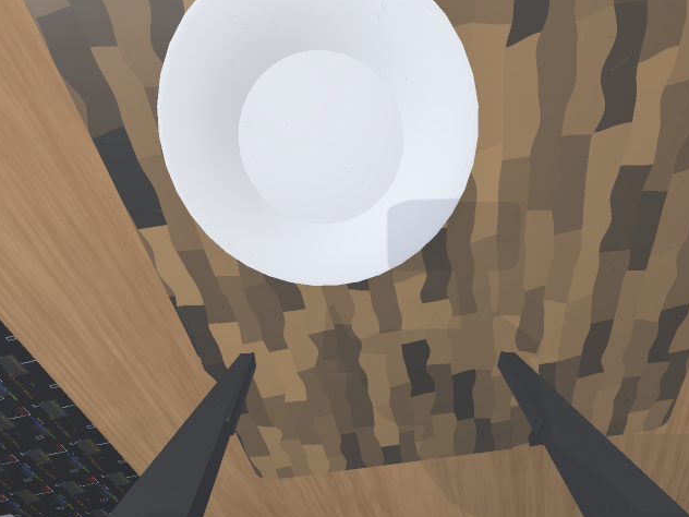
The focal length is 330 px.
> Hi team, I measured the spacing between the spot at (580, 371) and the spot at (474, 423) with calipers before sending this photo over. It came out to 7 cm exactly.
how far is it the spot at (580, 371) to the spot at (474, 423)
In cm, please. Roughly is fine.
7 cm.
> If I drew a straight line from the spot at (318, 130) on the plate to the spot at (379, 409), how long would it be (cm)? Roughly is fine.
16 cm.
